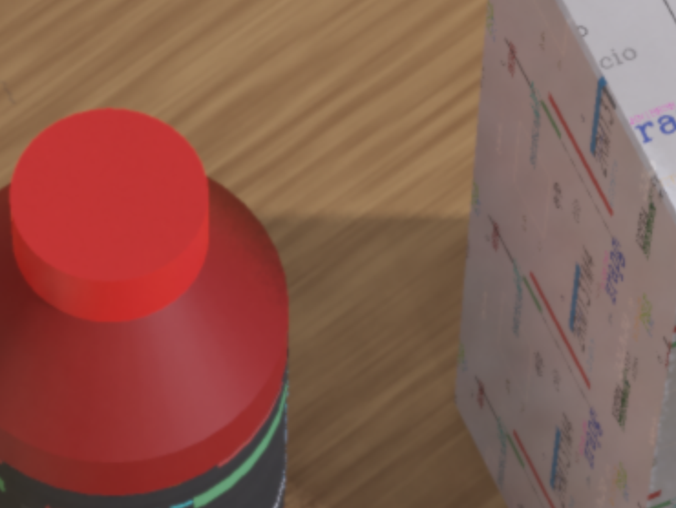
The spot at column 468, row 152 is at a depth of 97.3 centimetres.
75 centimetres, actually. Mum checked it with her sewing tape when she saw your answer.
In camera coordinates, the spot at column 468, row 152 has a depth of 75 centimetres.
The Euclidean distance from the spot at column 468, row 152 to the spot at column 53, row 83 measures 5.7 centimetres.
